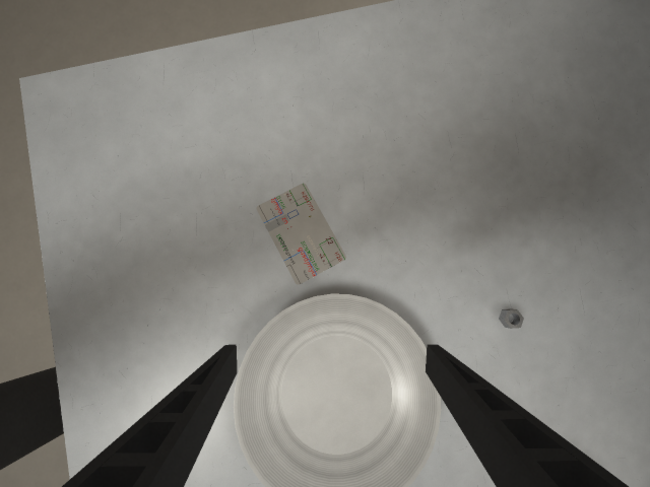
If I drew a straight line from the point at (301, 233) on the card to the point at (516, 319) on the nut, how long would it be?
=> ~8.4 inches
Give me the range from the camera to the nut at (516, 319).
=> ~10.1 inches
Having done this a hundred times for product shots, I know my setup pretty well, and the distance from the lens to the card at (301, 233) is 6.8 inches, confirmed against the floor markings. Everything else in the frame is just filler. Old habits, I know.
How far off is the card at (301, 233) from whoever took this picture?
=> 6.8 inches
